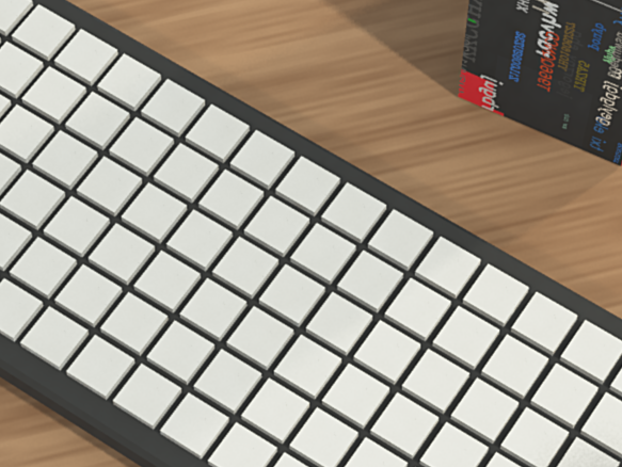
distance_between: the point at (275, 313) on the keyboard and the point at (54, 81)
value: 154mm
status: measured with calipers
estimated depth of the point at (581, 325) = 917mm
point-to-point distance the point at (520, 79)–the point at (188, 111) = 150mm
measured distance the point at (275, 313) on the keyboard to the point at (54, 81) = 154mm
